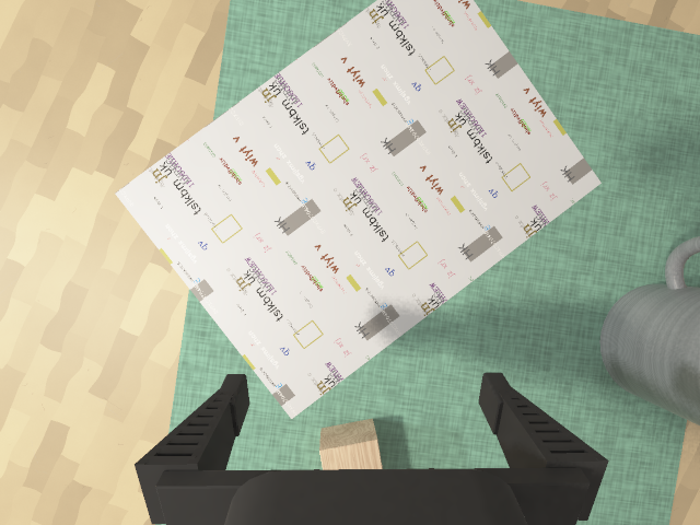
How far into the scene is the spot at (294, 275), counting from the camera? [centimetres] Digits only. 26.8
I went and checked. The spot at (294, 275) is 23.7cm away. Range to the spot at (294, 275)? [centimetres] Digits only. 23.7
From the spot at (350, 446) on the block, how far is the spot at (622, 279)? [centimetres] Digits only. 21.4
